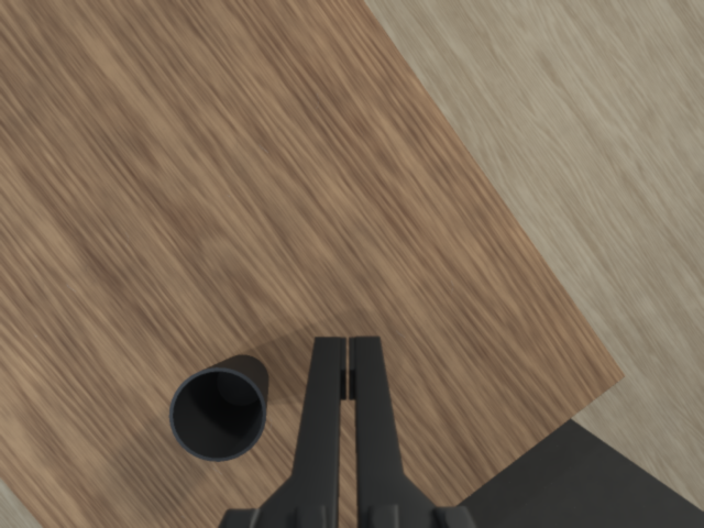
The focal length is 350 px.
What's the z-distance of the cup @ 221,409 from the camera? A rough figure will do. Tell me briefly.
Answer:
Roughly 34 cm from the viewpoint.
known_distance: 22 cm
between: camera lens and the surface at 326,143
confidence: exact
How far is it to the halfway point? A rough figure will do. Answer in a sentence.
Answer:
That would be 11 cm.
